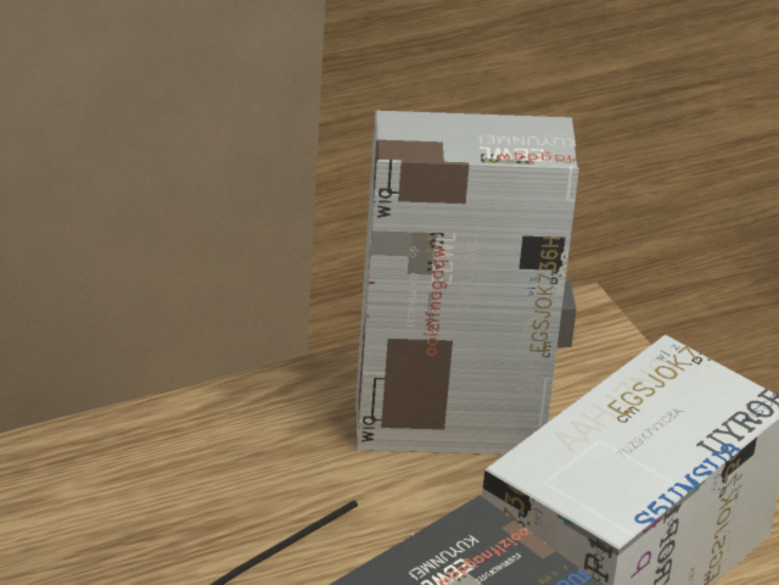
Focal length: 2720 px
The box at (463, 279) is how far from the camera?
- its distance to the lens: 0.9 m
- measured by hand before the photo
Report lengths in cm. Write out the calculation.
Depth = 90.0 cm (your figure)
Answer: 90.0 cm
